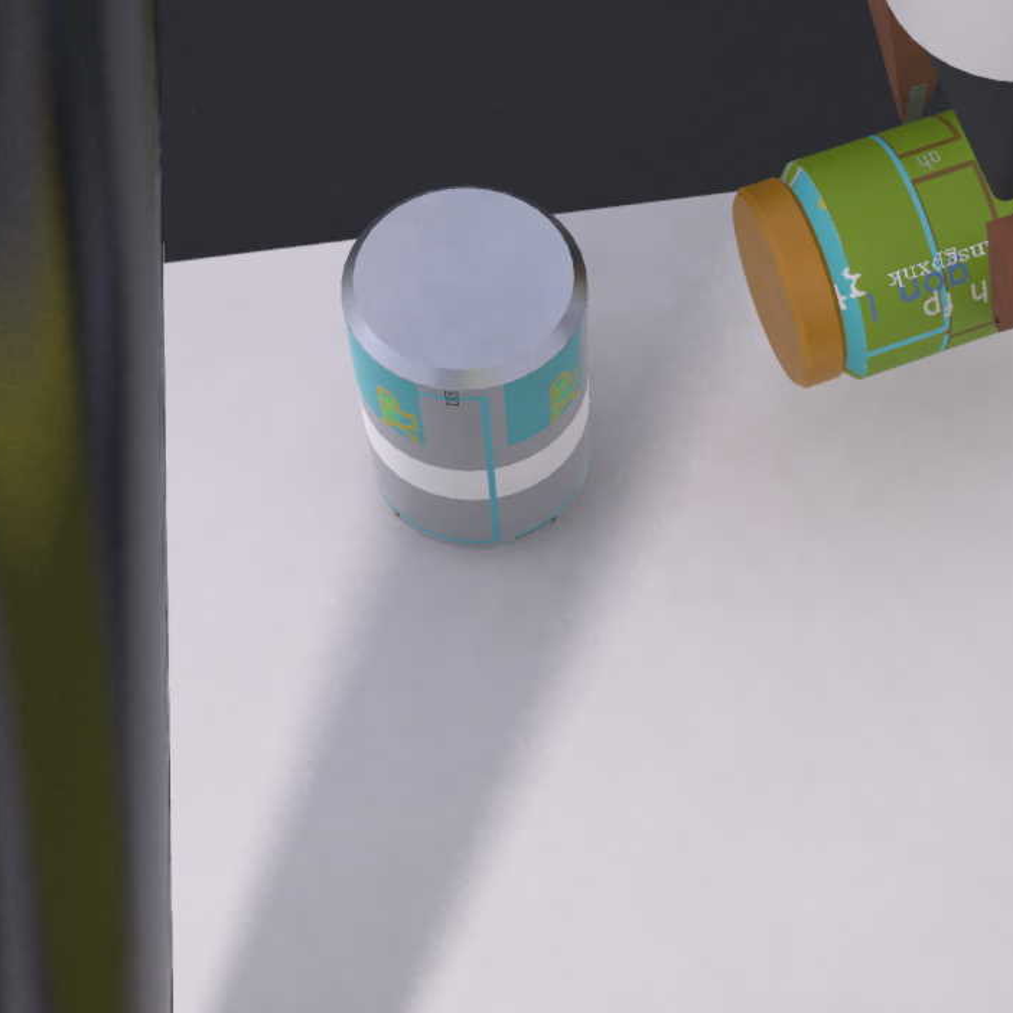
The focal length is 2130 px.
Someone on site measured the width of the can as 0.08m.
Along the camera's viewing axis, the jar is 0.75m out.
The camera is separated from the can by 0.7m.
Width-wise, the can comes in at 0.08m.
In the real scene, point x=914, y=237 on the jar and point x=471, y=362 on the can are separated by 0.16m, point to point.
